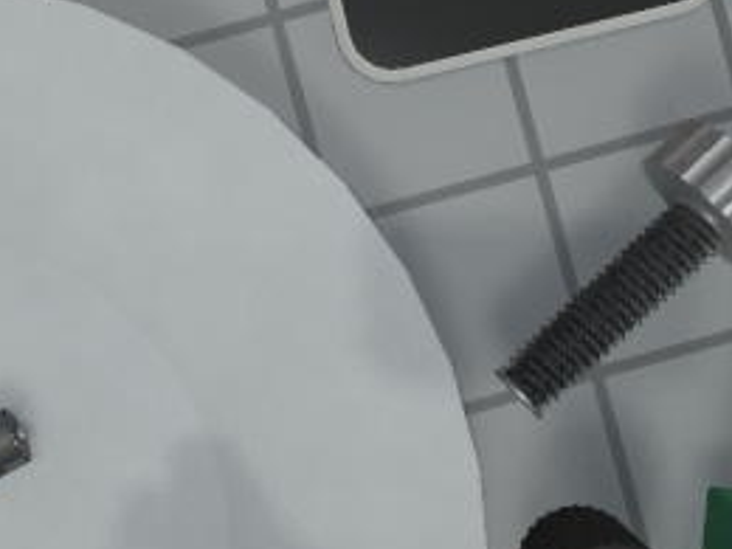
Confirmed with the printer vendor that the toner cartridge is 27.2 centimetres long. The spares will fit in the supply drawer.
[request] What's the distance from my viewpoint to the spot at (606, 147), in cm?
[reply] 26.3 centimetres
